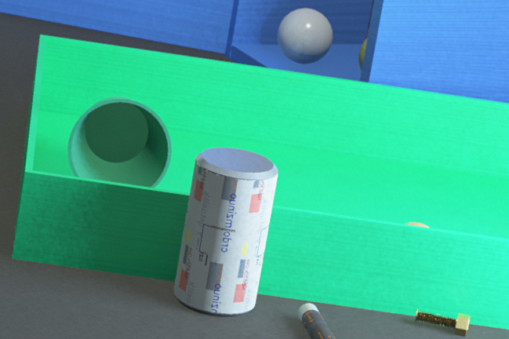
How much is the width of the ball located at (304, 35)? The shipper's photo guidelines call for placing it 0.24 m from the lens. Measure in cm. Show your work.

Depth ~ 297.2 cm
Endpoints: (278, 36), (332, 36)
Apparent size = 332 - 278 = 54 px
Focal length ~ 2910 px
Physical size = depth * apparent size / focal length = 297.2 * 54 / 2910 = 5.5 cm
